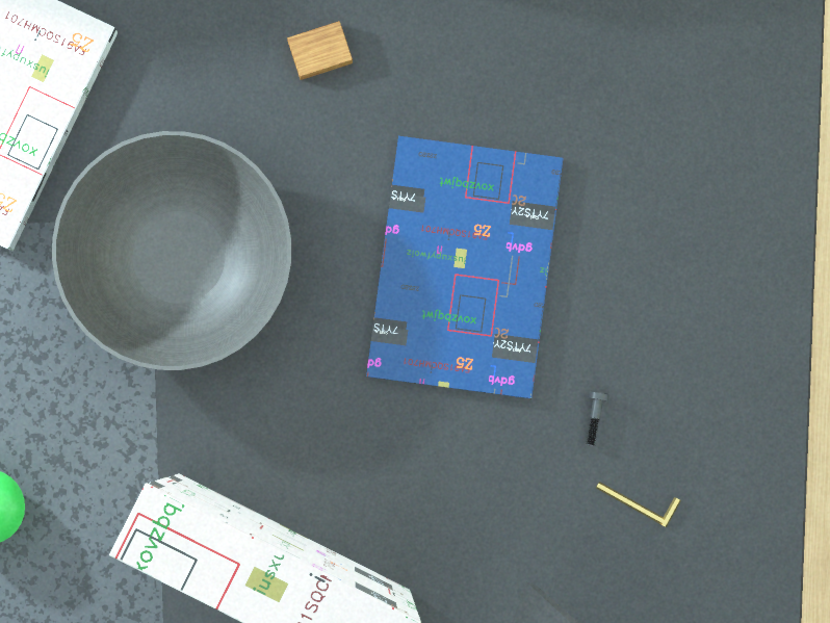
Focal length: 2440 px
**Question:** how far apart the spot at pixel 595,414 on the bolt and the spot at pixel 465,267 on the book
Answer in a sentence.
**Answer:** The distance from the spot at pixel 595,414 on the bolt to the spot at pixel 465,267 on the book is 0.15 metres.

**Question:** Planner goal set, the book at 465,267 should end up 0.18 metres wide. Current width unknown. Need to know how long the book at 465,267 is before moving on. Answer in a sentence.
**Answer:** The span of the book at 465,267 along its longest direction is 0.18 metres.

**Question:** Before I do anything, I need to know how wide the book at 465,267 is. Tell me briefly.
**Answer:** Edge to edge, the book at 465,267 spans 0.12 metres.

